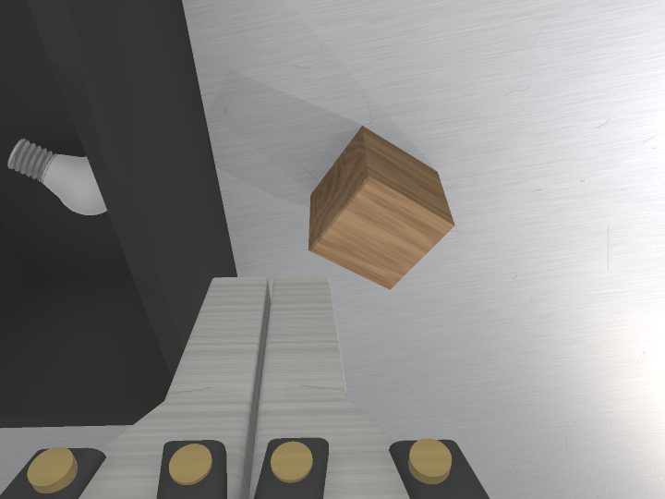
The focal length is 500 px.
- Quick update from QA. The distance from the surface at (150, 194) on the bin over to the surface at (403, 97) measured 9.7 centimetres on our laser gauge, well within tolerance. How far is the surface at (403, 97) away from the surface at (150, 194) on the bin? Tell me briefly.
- I get 9.7 centimetres.
